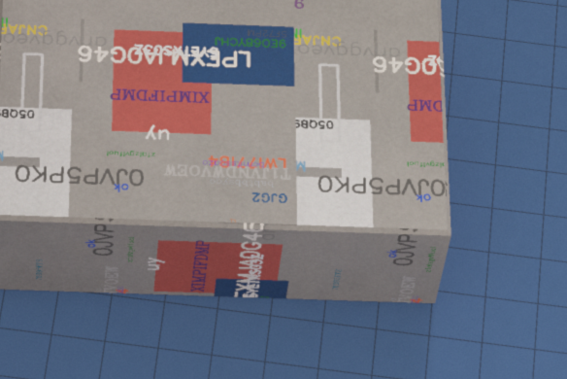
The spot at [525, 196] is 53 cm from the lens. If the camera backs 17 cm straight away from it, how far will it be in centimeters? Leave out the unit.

70

